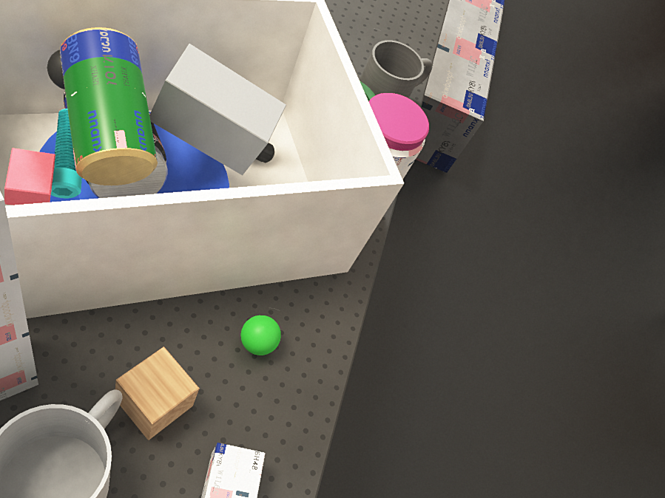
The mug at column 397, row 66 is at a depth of 0.909 m.
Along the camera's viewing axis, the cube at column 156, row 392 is 0.566 m out.
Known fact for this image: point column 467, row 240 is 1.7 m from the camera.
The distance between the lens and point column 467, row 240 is 1.7 m.
